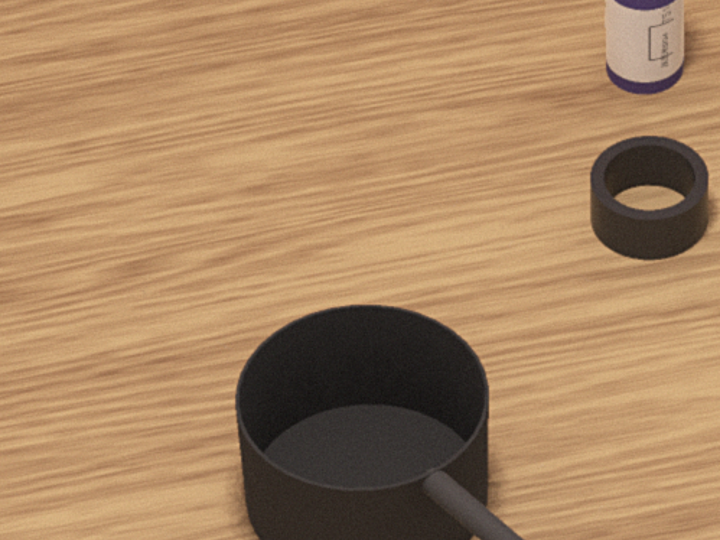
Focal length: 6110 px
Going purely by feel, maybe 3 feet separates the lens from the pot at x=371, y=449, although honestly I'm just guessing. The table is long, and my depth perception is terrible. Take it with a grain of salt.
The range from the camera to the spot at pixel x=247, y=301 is 17 feet.
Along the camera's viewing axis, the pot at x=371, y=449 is 16 feet out.
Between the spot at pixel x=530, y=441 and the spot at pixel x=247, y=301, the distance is 1 foot.
